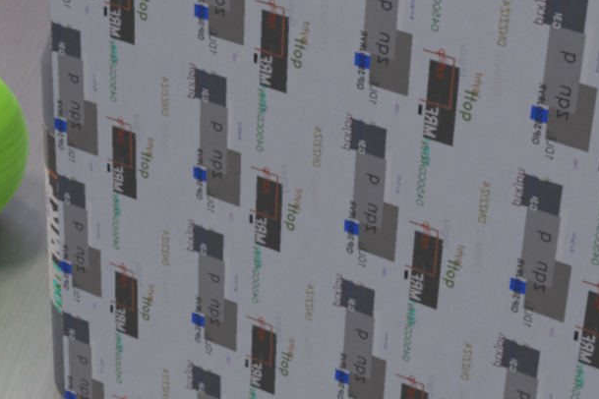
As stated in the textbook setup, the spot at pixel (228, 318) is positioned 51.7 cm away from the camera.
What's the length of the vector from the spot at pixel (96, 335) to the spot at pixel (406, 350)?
11.7 cm
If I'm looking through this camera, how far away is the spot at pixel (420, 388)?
48.7 cm
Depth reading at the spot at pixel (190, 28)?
47.8 cm
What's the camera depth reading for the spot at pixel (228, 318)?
51.7 cm
